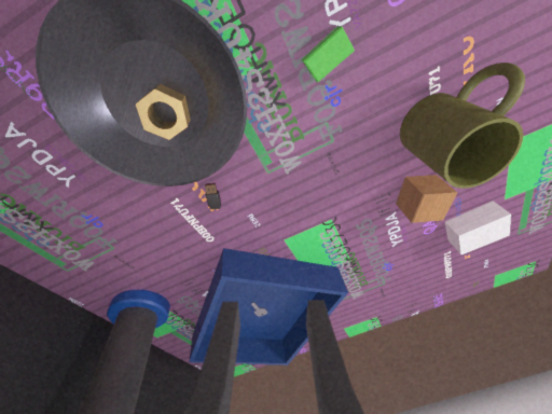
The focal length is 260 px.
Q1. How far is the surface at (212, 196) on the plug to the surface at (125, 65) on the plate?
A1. ~14.8 cm

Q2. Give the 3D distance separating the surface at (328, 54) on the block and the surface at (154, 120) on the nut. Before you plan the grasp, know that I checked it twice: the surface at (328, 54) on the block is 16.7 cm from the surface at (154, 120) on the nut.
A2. 16.7 cm

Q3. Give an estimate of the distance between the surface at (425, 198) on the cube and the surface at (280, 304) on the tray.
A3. ~30 cm

